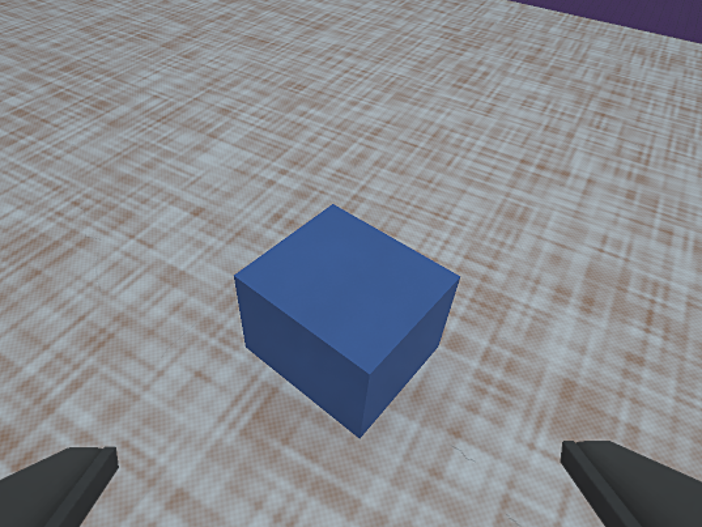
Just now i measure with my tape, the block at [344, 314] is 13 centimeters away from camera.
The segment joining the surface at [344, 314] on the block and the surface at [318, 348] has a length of 1.1 centimeters.
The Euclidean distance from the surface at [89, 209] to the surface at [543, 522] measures 19.5 centimeters.
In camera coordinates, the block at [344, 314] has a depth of 13 centimeters.
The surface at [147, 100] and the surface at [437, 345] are 20.7 centimeters apart.
